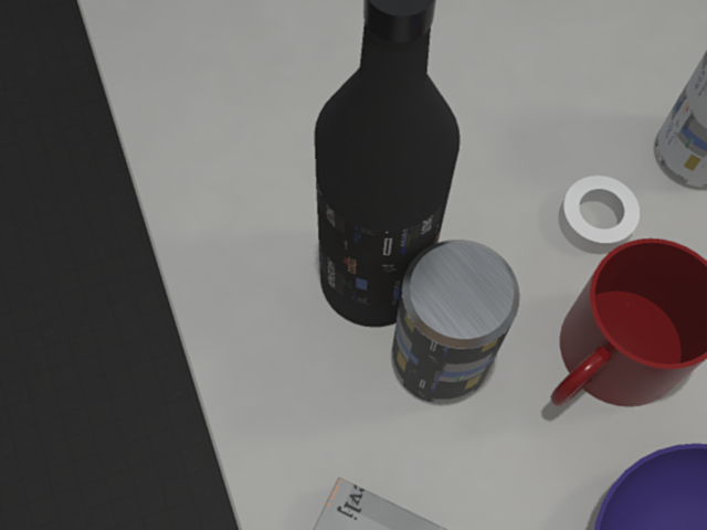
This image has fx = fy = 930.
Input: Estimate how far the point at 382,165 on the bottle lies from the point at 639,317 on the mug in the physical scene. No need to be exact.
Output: 27 centimetres.
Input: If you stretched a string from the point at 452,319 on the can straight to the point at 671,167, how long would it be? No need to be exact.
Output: 26 centimetres.
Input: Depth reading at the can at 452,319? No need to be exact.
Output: 51 centimetres.
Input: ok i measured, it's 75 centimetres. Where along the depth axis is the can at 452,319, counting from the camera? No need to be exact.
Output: 75 centimetres.
